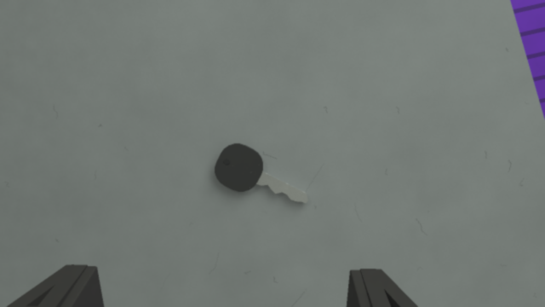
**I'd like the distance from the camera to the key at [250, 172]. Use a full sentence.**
The camera sees the key at [250, 172] at a depth of 24.7 cm.

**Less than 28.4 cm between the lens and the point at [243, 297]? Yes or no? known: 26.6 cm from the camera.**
Yes.

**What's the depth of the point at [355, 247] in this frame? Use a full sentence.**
The camera sees the point at [355, 247] at a depth of 26.2 cm.

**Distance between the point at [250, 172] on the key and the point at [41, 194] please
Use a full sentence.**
A string stretched from the point at [250, 172] on the key to the point at [41, 194] would measure 12.6 cm.

